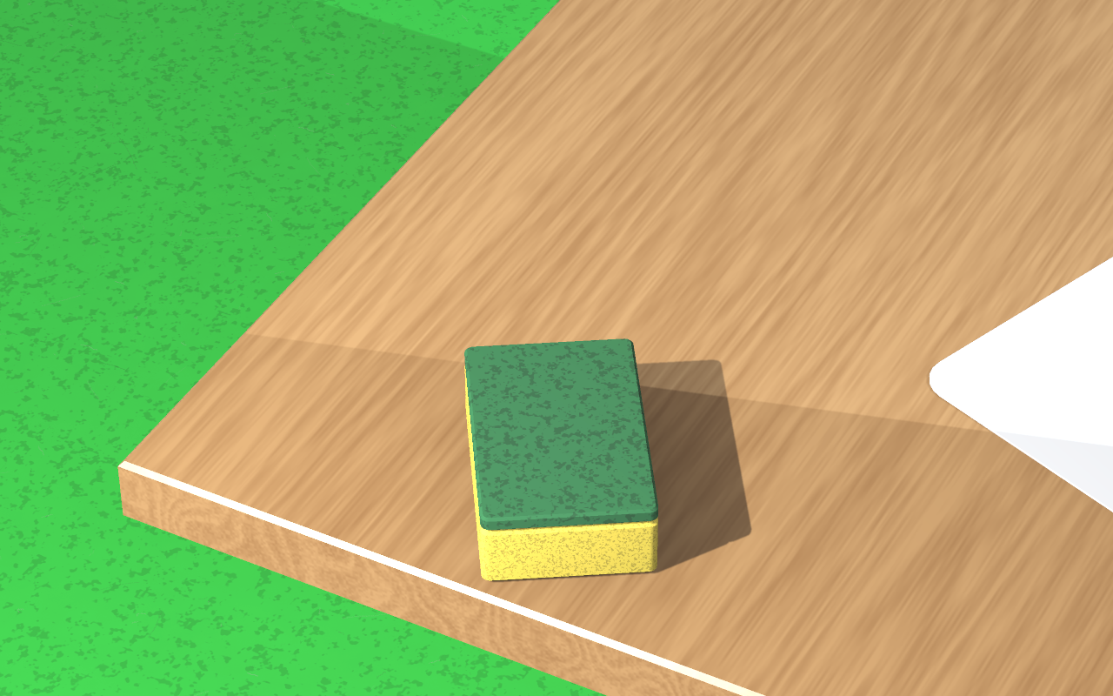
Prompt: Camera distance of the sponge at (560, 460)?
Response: Its depth is about 1.28 m.

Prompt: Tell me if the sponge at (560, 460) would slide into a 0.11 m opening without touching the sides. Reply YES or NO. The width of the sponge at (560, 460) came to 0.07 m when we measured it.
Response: YES.

